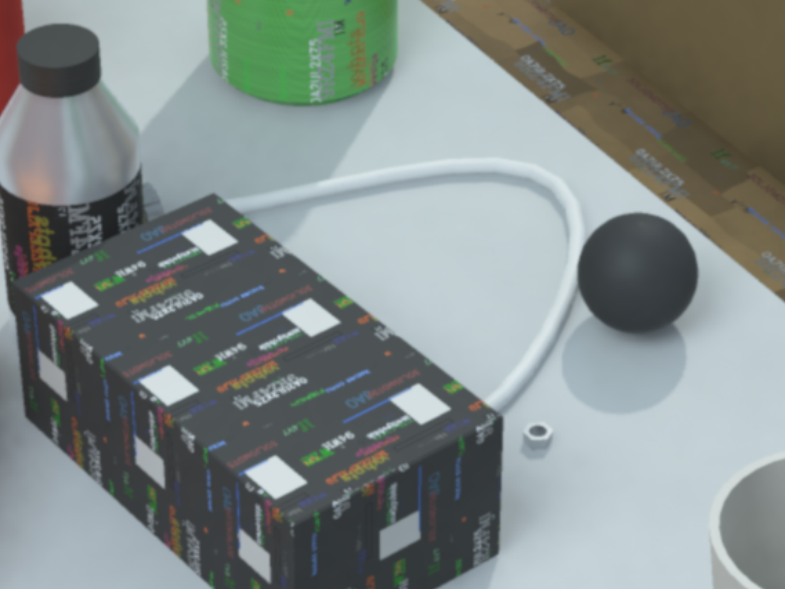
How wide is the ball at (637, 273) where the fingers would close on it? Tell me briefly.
Just about 4.6 centimeters.
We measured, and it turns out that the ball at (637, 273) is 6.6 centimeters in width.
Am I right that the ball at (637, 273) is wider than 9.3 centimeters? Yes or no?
No
